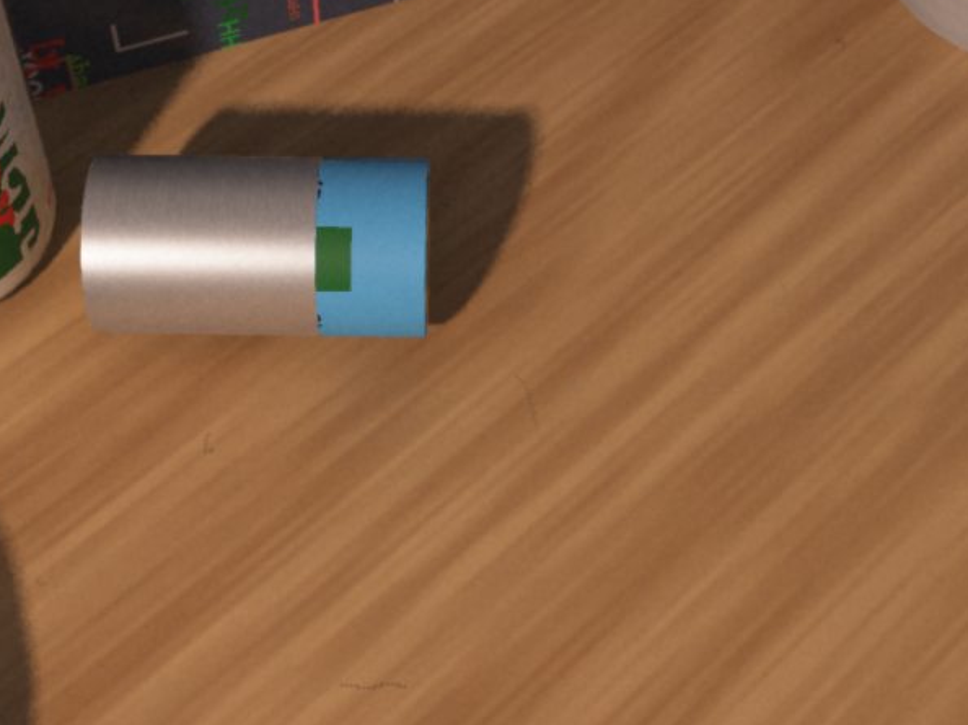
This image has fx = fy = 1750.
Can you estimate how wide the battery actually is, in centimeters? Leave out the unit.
3.2

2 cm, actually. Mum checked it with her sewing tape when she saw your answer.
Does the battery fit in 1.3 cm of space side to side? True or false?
false

